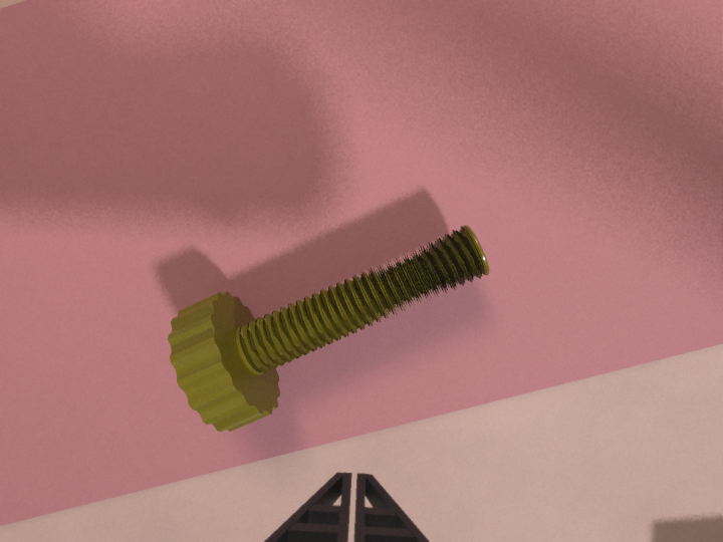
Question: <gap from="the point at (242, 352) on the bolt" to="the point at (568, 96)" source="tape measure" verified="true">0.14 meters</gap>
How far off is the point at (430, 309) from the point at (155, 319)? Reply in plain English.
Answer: The point at (155, 319) and the point at (430, 309) are 0.105 meters apart.

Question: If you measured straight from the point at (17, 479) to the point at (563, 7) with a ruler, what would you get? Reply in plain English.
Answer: The Euclidean distance from the point at (17, 479) to the point at (563, 7) measures 0.275 meters.

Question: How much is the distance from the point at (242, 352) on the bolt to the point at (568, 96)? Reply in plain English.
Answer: Taking depth into account, the point at (242, 352) on the bolt and the point at (568, 96) are 0.14 meters apart.

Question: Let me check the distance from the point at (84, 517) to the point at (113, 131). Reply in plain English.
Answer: A string stretched from the point at (84, 517) to the point at (113, 131) would measure 0.16 meters.

